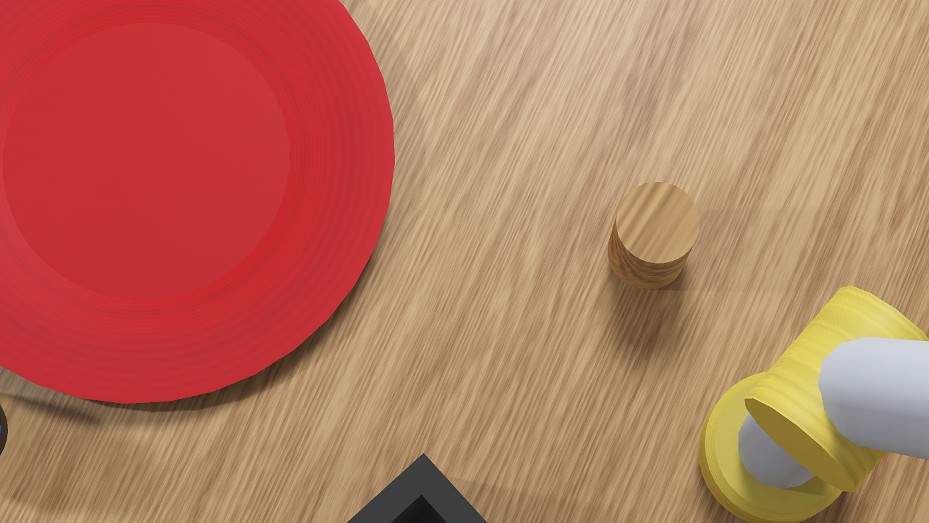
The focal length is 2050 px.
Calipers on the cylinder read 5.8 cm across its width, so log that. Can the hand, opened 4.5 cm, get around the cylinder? No.
